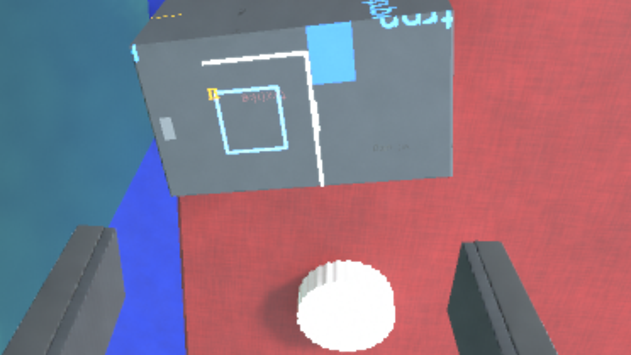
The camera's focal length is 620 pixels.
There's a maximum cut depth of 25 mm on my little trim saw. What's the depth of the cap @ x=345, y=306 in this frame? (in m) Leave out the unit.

0.298

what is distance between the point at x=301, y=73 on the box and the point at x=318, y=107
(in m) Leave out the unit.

0.011

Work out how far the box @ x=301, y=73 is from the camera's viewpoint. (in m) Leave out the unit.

0.167

